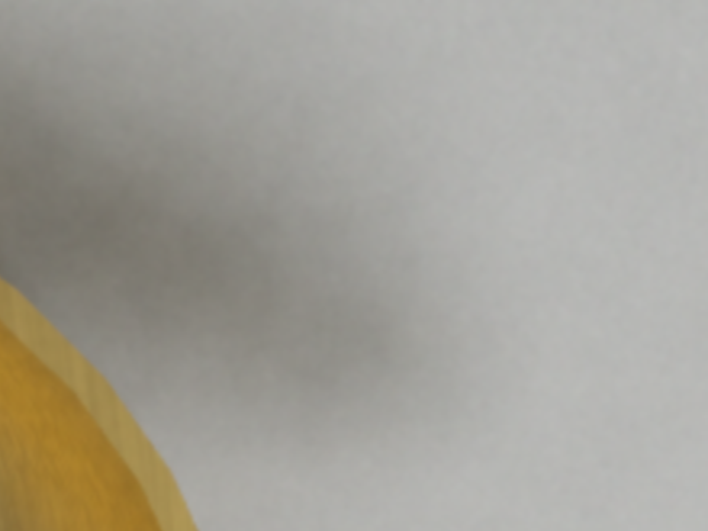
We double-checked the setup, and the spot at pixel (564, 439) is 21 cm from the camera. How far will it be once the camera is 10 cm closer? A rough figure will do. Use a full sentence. It works out to 11 cm.
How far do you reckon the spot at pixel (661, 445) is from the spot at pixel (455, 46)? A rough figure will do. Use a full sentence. The distance from the spot at pixel (661, 445) to the spot at pixel (455, 46) is 6 cm.
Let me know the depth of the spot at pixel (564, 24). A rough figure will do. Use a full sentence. The camera is separated from the spot at pixel (564, 24) by 18 cm.
